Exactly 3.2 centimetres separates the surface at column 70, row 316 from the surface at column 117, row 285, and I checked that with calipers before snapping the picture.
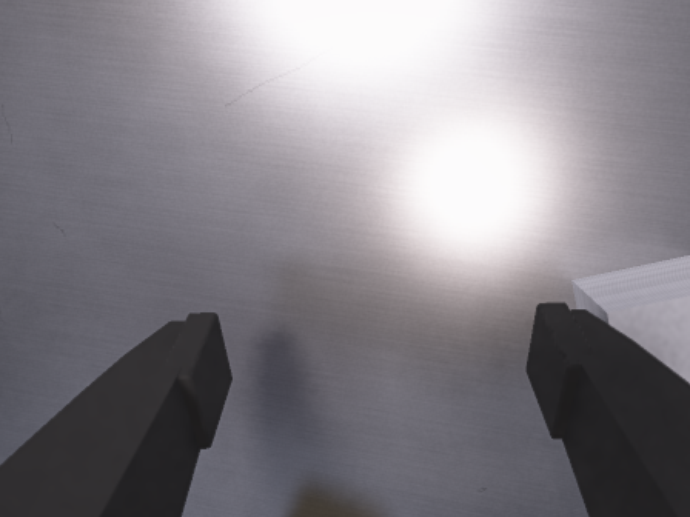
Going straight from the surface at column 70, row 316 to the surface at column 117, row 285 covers 3.2 centimetres.
